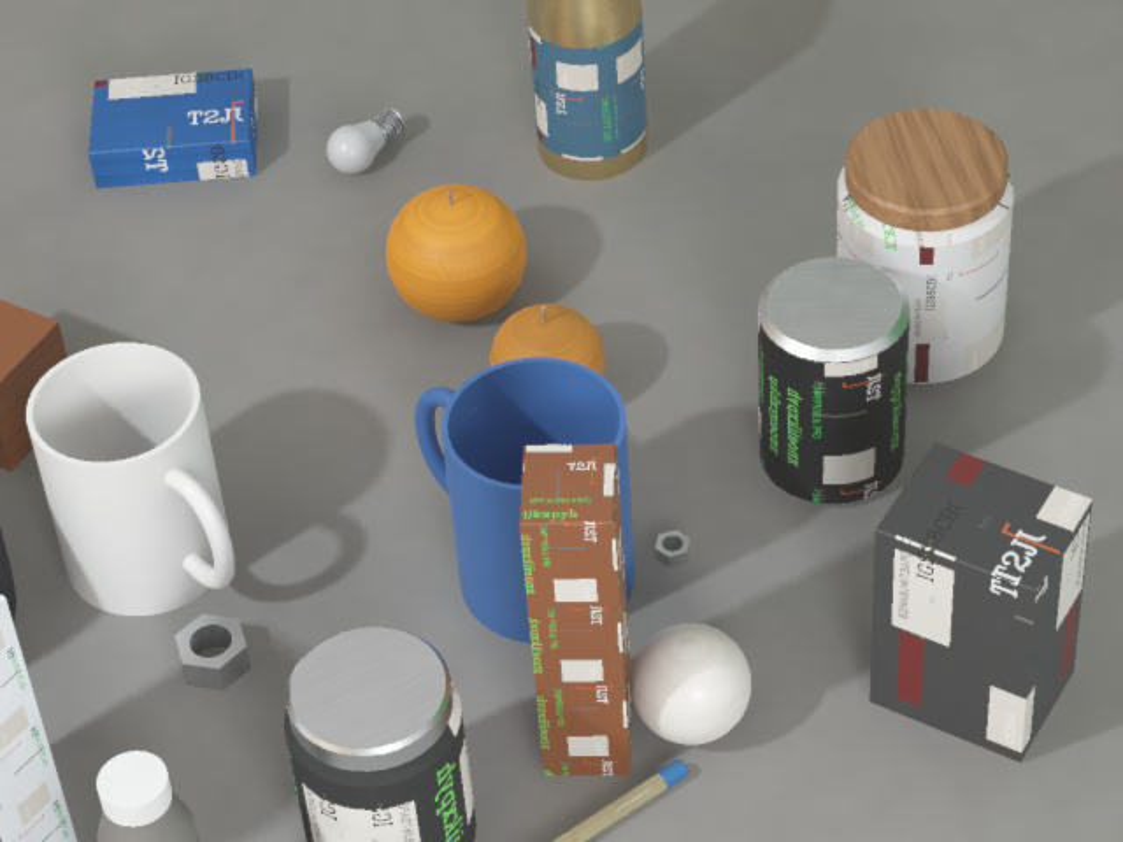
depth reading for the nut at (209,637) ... 1.43 m
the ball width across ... 0.06 m
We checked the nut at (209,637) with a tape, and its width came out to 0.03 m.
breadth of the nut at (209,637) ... 0.03 m
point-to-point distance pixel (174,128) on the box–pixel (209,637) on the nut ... 0.35 m
